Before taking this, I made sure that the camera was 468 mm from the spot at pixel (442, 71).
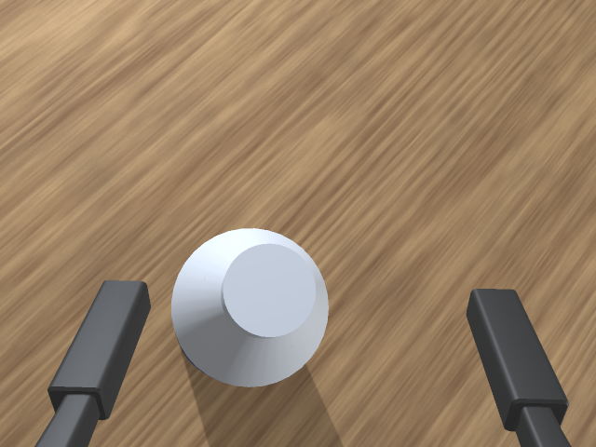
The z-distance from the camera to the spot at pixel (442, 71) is 468 mm.
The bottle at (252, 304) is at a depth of 200 mm.
